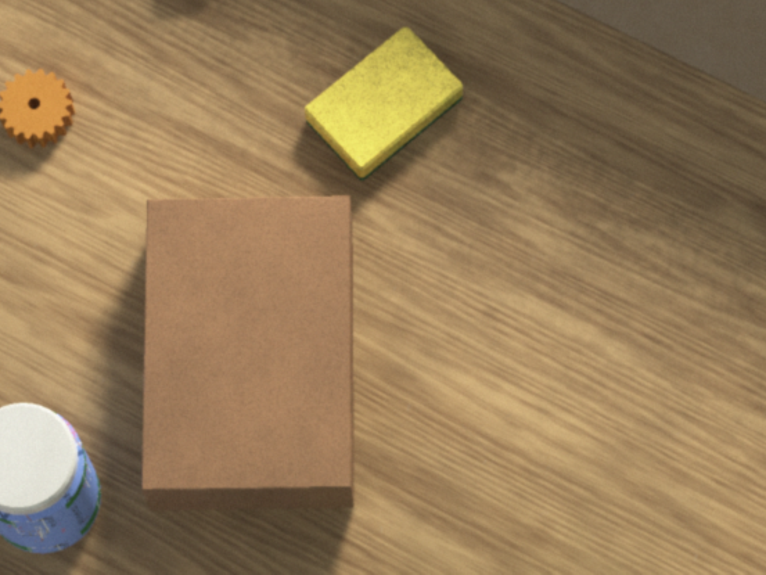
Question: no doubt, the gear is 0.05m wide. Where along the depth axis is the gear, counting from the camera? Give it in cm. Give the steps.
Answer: True size = 5.0 cm (given)
Opposite edges: (0, 121), (69, 95)
Apparent size = √((69 − 0)² + (121 − 95)²) = 74 px
Focal length ≈ 2890 px
Distance = focal length × true size ÷ apparent size = 2890 × 5.0 ÷ 74 = 195.3 cm
